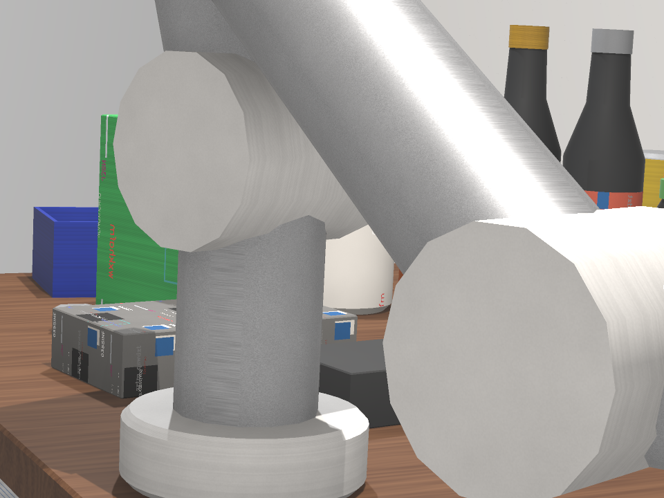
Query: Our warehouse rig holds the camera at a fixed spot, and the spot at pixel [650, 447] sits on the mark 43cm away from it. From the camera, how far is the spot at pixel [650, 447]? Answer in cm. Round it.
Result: The camera sees the spot at pixel [650, 447] at a depth of 43cm.
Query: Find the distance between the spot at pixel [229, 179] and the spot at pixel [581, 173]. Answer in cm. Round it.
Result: The straight-line distance between the spot at pixel [229, 179] and the spot at pixel [581, 173] is 42cm.
